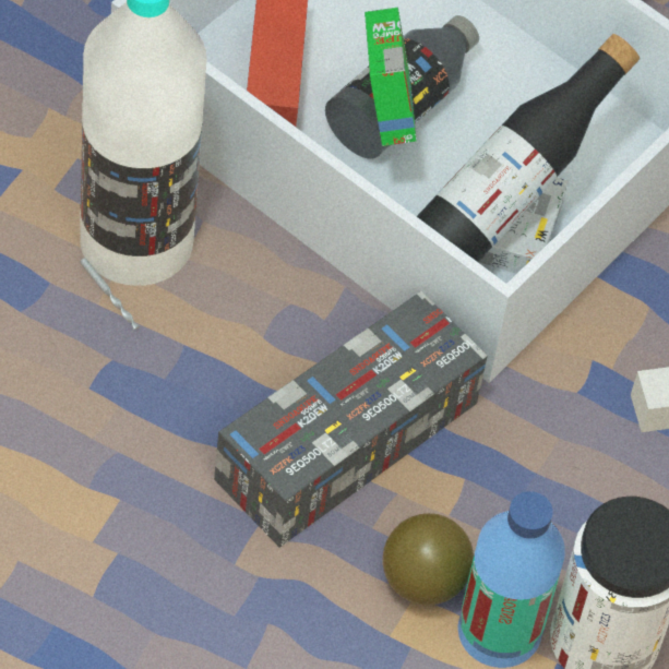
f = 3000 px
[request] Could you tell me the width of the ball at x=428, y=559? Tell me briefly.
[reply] Around 0.06 m, I'd say.
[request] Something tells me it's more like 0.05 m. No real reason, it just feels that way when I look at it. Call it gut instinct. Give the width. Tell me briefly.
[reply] Maybe 0.06 m.
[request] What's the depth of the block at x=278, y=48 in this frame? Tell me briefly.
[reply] Estimated at 2.42 m.
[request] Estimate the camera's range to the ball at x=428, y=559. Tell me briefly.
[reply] Around 2.16 m.
